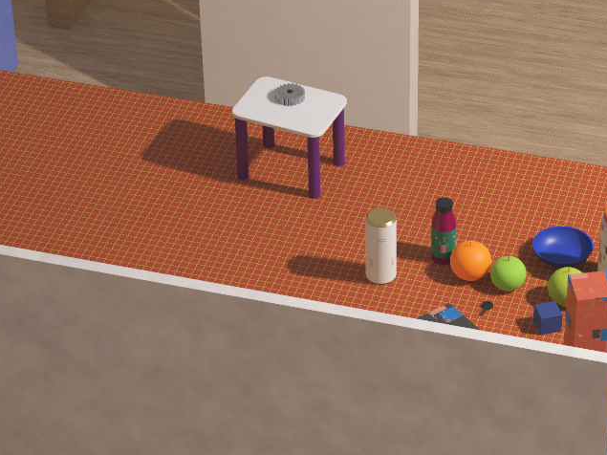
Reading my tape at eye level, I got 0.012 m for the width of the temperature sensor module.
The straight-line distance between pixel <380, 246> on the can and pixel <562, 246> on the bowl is 0.35 m.
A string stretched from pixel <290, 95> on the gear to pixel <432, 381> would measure 1.15 m.
